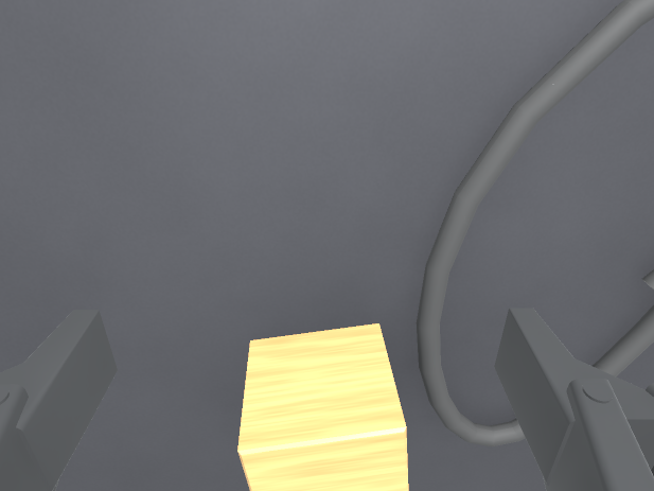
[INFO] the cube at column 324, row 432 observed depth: 11cm
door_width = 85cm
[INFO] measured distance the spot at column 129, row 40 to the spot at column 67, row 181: 4cm
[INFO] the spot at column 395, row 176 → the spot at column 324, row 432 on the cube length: 6cm
